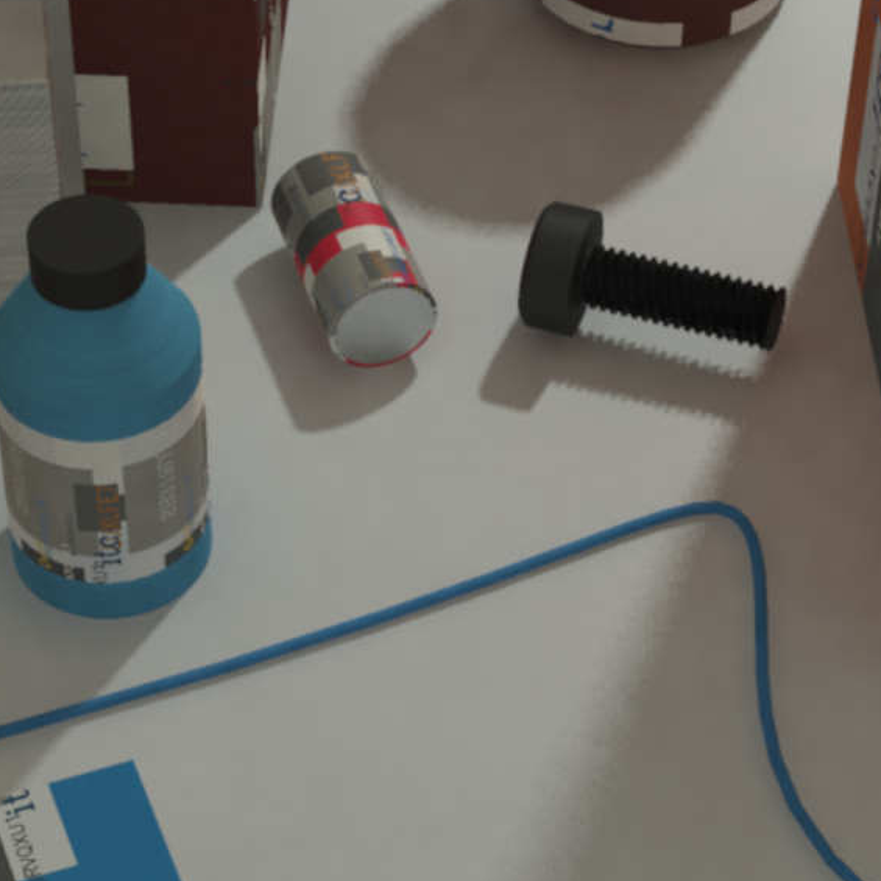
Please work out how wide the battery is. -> 32 millimetres
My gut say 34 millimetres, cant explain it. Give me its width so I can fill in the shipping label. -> 32 millimetres
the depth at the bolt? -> 956 millimetres
